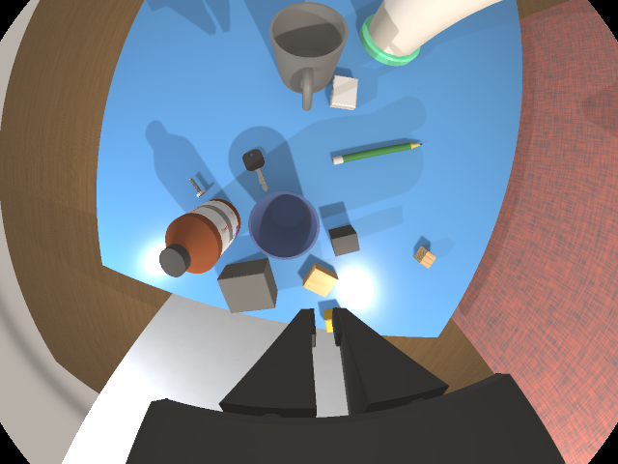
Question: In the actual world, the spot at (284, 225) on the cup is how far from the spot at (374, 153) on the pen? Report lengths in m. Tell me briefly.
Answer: I'd say 0.16 m.

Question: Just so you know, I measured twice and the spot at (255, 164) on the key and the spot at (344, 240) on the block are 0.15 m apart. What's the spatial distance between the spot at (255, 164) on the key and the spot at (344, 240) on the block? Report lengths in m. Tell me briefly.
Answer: It's 0.15 m.

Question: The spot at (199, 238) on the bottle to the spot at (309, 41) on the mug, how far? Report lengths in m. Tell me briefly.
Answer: It comes to 0.26 m.

